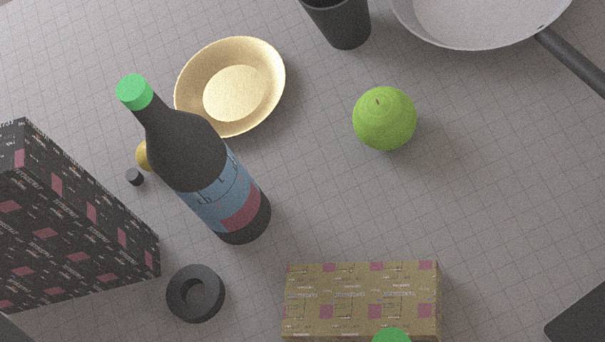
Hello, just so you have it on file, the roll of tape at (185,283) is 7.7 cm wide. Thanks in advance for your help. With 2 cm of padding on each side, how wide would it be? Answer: 11.7 cm.
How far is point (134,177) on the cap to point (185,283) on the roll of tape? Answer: About 19.6 cm.
